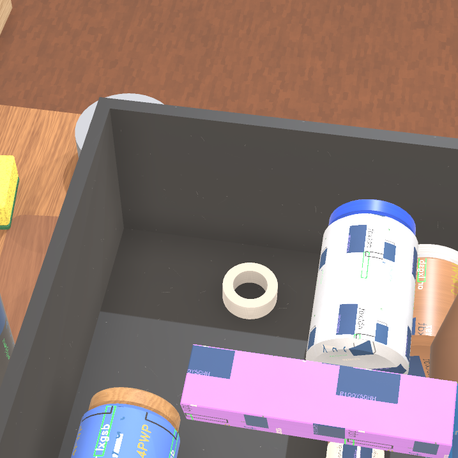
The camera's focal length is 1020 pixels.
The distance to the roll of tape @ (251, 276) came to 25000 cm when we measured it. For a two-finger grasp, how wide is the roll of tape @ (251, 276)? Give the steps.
25000 cm can't be right, so I'll go by the picture.
Distance ~ 93.6 cm
Edge pixels: (223, 290), (277, 290)
Span in the image = 277 - 223 = 54 px
Actual span = distance * span in the image / focal length = 93.6 * 54 / 1020 = 5.0 cm
